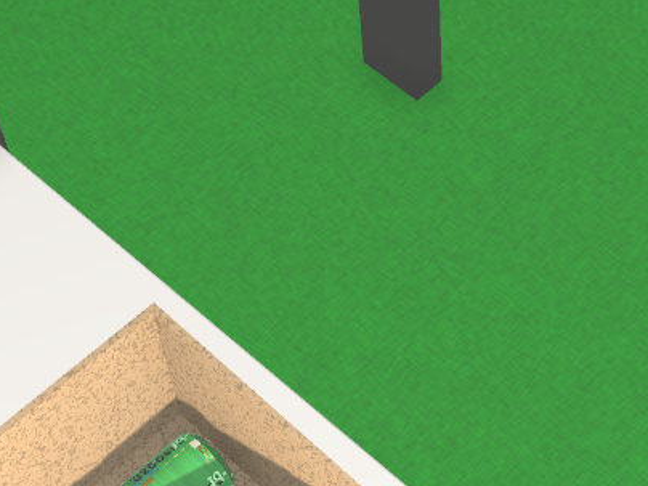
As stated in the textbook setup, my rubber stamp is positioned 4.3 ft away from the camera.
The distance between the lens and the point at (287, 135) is 8.7 ft.
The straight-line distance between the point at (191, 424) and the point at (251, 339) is 2.6 ft.
